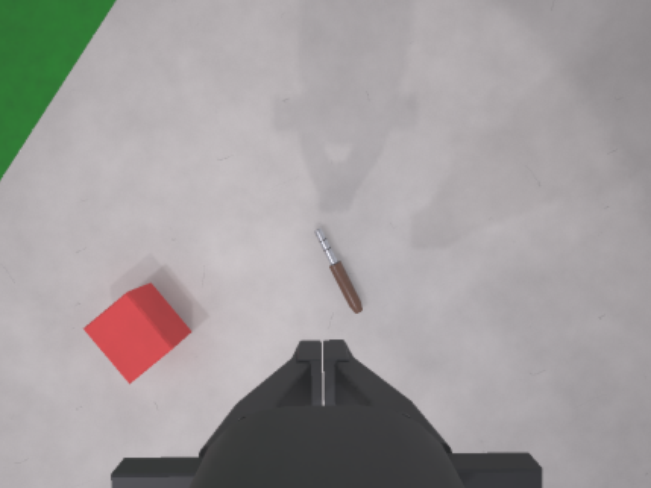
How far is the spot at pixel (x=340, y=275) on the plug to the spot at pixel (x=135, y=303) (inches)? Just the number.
5.8
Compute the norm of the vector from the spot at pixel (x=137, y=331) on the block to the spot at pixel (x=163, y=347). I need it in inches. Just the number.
0.8
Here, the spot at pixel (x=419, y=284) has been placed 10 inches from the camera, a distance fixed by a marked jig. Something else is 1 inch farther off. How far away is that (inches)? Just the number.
11
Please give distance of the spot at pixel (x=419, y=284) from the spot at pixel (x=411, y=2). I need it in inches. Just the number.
8.3
